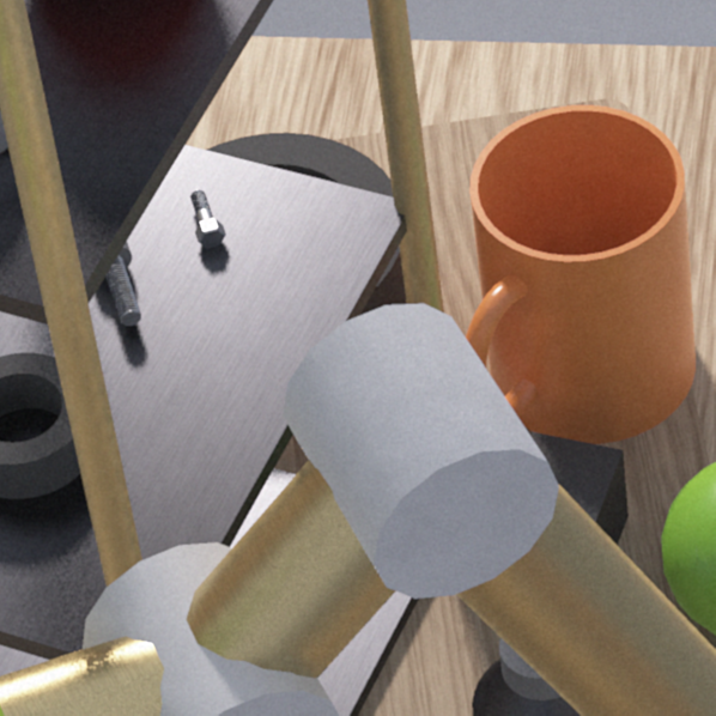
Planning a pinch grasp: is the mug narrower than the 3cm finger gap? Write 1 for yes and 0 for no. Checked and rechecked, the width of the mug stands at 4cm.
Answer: 0
